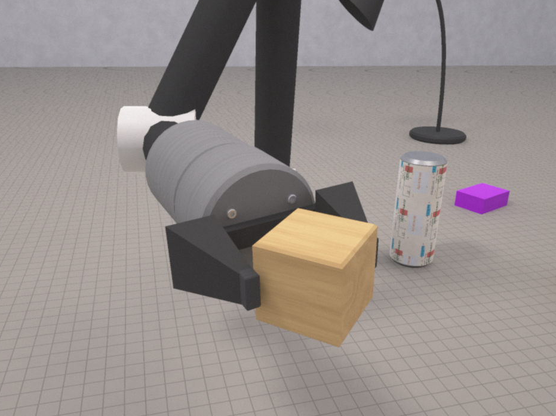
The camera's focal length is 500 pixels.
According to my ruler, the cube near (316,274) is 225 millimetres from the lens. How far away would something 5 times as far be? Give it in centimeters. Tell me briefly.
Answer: That would be 112.5 cm.
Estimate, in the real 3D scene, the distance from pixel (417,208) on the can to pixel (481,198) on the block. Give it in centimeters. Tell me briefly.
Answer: From pixel (417,208) on the can to pixel (481,198) on the block it is 29.5 cm.
